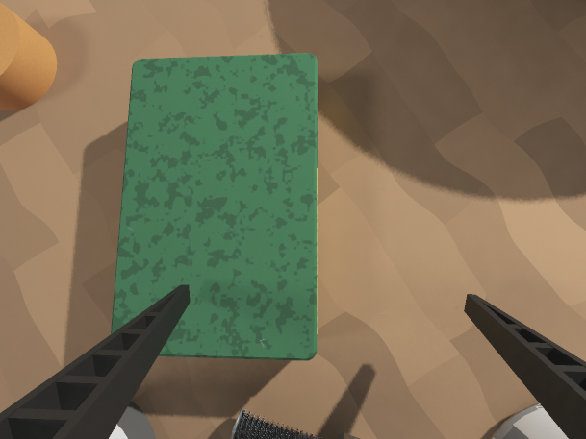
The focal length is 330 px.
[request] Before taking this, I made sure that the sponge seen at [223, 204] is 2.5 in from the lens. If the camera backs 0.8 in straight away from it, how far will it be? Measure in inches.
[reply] 3.3
